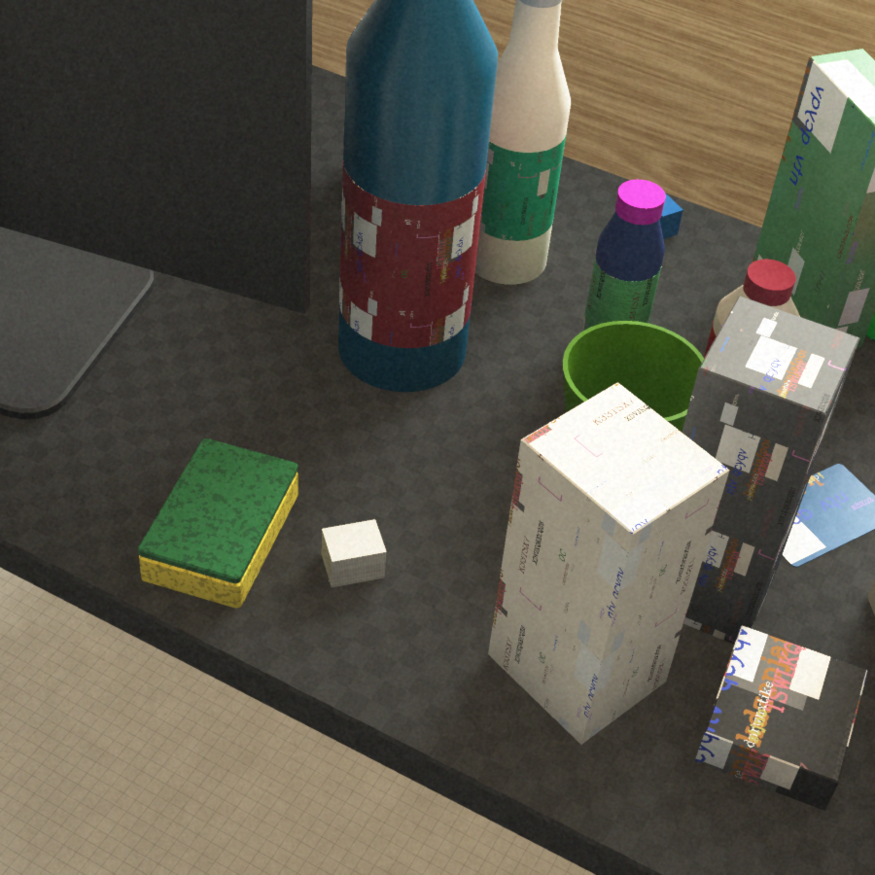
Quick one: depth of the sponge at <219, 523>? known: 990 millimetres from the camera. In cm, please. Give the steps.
Depth ≈ 99.0 cm (given)
There's nothing to calculate: the depth is 99.0 cm.
